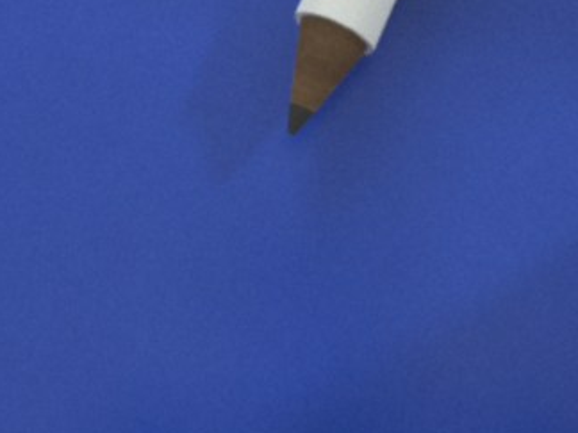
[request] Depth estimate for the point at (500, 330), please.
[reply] roughly 151mm
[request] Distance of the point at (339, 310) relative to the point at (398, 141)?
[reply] roughly 33mm
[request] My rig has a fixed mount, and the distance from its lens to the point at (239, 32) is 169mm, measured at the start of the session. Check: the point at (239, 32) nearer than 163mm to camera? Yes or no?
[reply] no
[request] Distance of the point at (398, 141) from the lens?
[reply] roughly 166mm
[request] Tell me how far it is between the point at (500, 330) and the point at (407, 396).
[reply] roughly 23mm
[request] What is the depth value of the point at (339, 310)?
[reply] roughly 164mm
